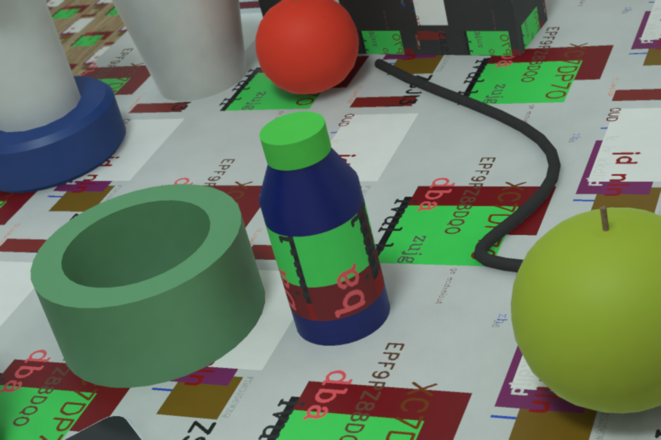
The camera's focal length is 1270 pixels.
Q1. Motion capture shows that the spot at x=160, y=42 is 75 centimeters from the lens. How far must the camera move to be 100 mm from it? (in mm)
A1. 650

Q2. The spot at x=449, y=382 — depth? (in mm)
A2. 495

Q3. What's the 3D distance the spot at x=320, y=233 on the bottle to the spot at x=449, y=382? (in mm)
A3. 78

